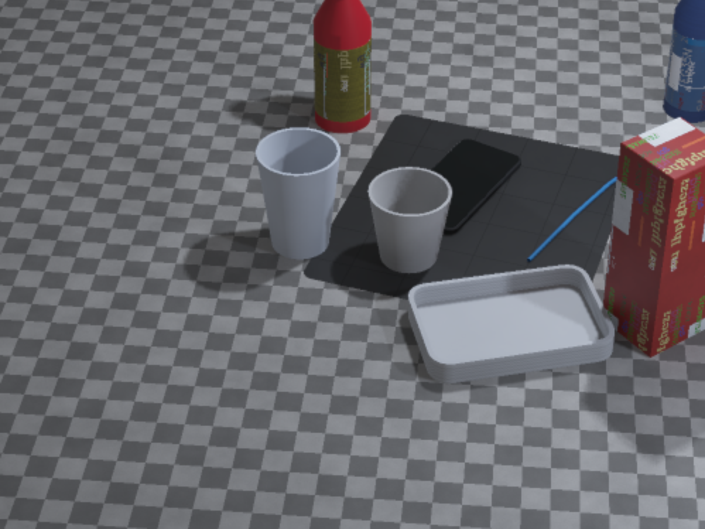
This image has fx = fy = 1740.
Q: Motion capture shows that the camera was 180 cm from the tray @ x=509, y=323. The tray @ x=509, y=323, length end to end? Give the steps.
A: Distance from the camera = 180.0 cm (from the question)
Edge pixels: (415, 336), (604, 309)
Size in pixels = √((604 - 415)² + (336 - 309)²) = 191 px
Physical size = distance from the camera × size in pixels / focal length = 180.0 × 191 / 1740 = 19.8 cm
